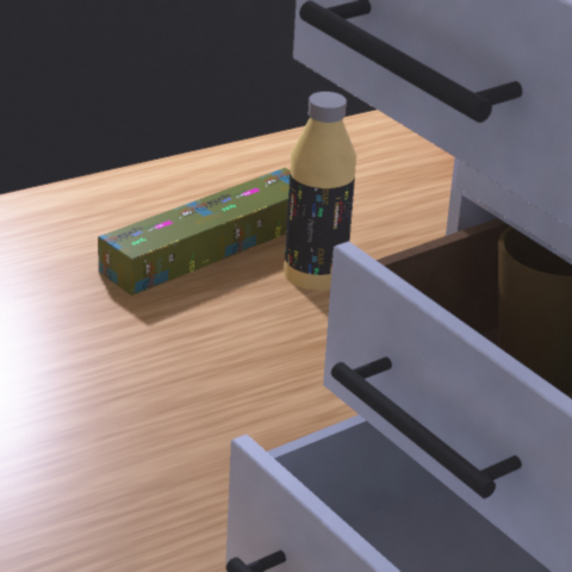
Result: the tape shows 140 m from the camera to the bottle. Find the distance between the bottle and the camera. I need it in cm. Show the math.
140 m can't be right, so I'll go by the picture.
Real size ~ 16.8 cm
Opposite edges: (313, 288), (328, 92)
Apparent size = sqrt((328 - 313)**2 + (288 - 92)**2) = 197 px
Focal length ~ 1690 px
Distance from the camera = focal length * real size / apparent size = 1690 * 16.8 / 197 = 144.1 cm
